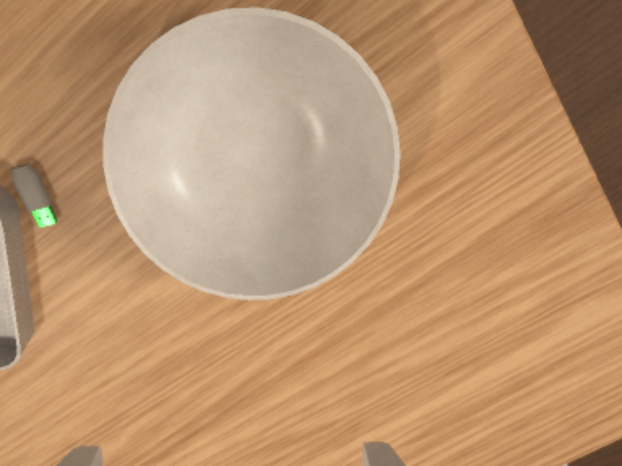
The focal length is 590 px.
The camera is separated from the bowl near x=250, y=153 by 37.2 cm.
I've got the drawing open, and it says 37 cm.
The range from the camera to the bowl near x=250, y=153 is 37 cm.
